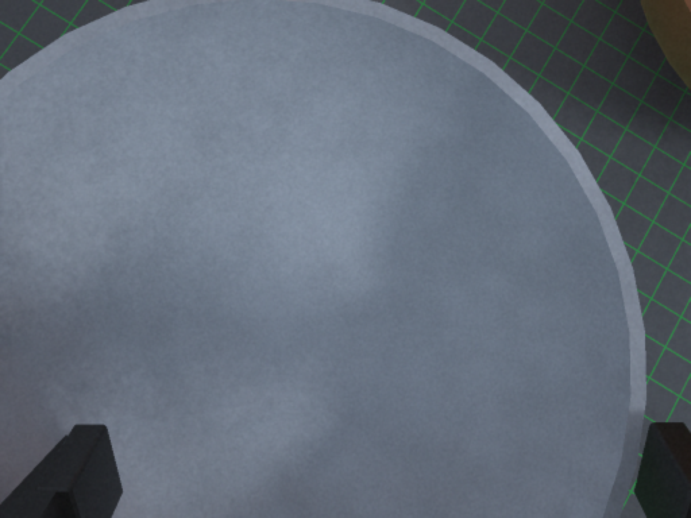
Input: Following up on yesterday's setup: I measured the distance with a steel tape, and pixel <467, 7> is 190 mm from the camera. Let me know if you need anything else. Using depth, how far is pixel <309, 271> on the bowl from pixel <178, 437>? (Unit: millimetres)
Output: 56 mm
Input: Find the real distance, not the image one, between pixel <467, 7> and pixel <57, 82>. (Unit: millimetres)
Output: I get 119 mm.
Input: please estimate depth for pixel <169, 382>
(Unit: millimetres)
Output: 167 mm from the camera.
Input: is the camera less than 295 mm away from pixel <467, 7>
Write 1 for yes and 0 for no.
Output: 1
